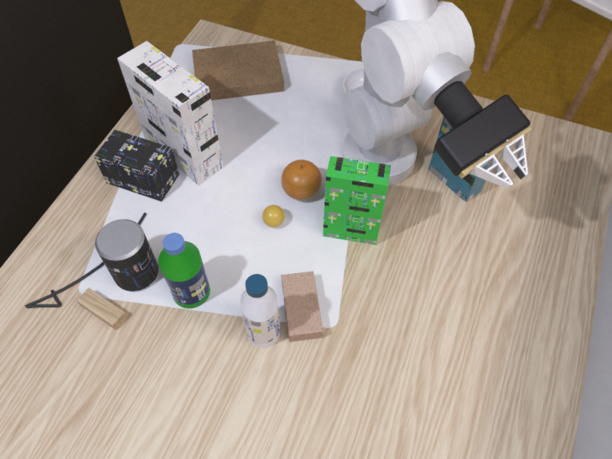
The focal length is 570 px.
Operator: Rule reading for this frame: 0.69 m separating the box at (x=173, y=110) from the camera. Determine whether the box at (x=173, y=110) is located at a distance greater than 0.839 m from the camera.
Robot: no
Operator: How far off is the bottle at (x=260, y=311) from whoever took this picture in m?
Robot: approx. 0.593 m
